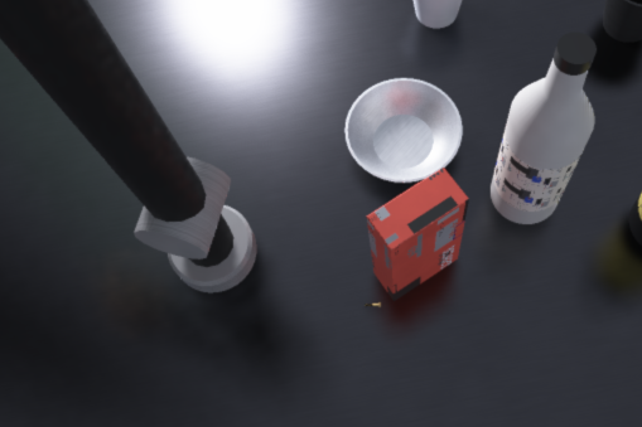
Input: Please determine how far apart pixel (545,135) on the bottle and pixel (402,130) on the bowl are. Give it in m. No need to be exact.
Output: 0.26
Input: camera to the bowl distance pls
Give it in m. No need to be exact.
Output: 0.92
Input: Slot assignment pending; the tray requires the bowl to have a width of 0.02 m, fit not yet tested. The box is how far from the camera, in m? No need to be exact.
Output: 0.69
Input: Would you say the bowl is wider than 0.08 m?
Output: Yes
